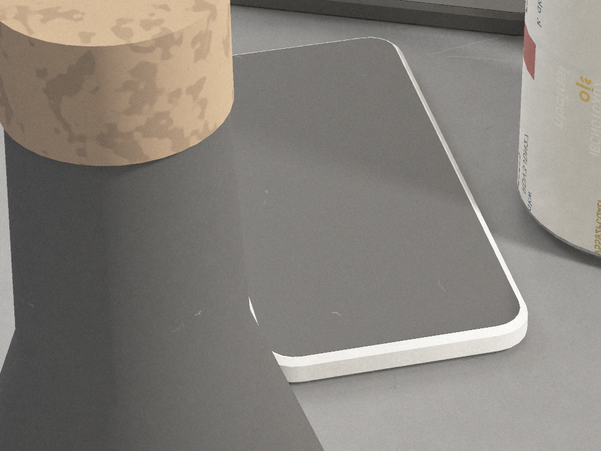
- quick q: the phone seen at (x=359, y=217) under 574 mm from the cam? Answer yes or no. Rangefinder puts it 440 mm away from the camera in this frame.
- Yes
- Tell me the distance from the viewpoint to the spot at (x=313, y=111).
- 470 mm
